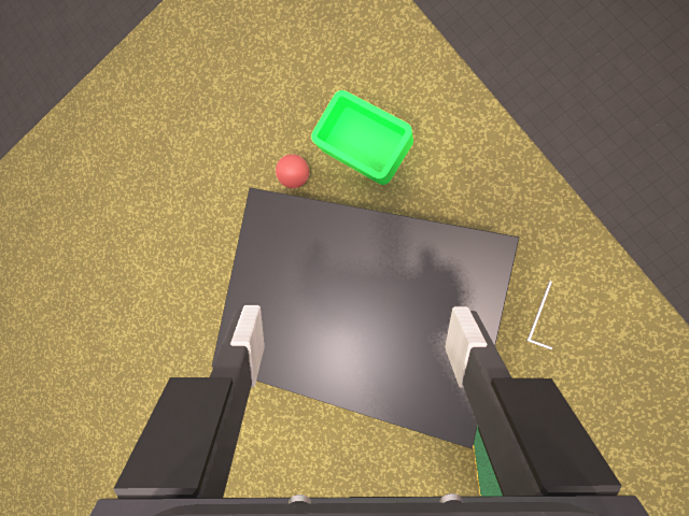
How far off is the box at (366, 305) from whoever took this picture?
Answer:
~34.7 centimetres
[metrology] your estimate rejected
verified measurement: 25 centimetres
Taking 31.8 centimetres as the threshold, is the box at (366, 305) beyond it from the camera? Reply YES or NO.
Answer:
NO
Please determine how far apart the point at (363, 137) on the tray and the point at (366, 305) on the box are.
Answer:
~15.4 centimetres
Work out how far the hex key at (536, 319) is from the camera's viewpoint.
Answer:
~28.8 centimetres
